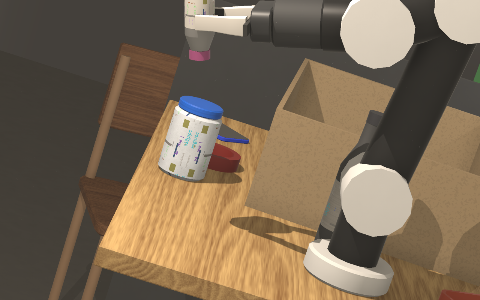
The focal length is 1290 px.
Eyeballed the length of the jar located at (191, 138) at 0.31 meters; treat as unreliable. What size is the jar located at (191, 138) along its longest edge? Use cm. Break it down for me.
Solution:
Distance ≈ 212.9 cm
Edge pixels: (178, 178), (203, 99)
Span in the image = √((203 − 178)² + (178 − 99)²) = 83 px
Actual span = distance × span in the image ÷ focal length = 212.9 × 83 ÷ 1290 = 13.7 cm
